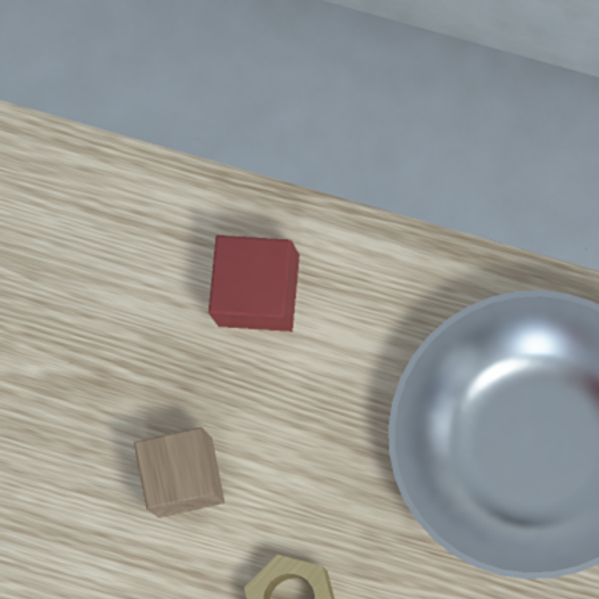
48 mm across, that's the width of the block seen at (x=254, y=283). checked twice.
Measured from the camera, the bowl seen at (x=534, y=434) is 1403 mm away.
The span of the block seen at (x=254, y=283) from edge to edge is 48 mm.
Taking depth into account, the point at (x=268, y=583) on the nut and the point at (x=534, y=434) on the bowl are 172 mm apart.
